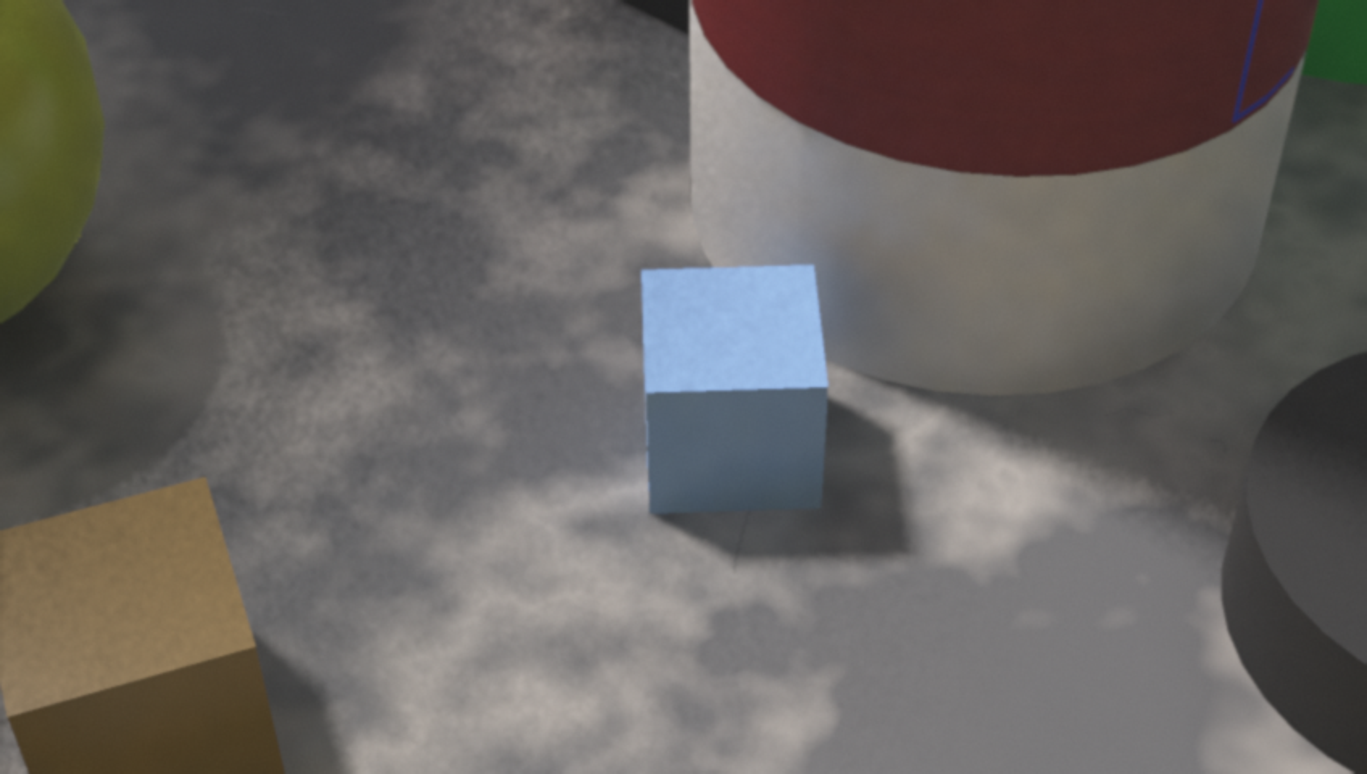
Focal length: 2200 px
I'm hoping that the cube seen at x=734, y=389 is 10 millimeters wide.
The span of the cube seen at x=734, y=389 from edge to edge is 23 millimeters.
